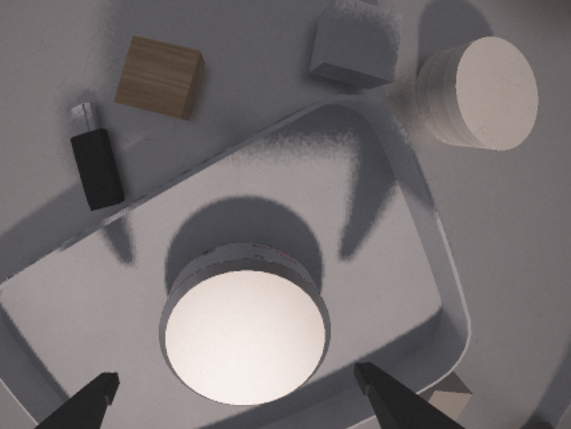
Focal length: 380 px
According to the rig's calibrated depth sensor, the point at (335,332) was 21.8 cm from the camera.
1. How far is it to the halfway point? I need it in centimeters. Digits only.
10.9
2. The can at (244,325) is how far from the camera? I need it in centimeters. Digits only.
17.1
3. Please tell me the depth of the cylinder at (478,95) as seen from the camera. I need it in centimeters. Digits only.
15.9
